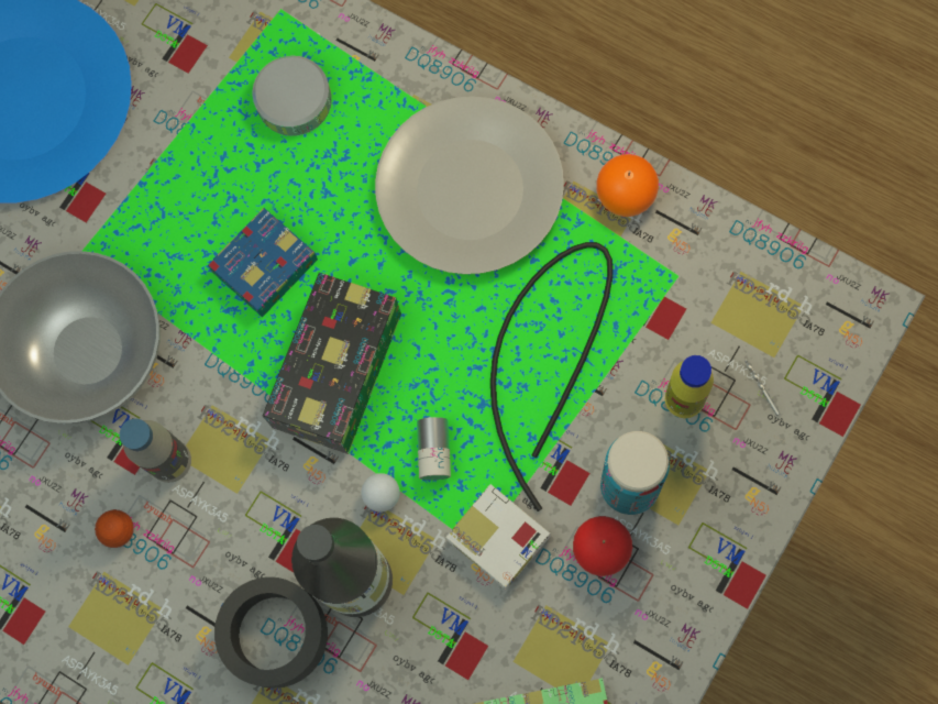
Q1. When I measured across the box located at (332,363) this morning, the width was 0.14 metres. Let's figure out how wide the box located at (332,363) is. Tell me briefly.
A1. The stated value is 0.14 metres.

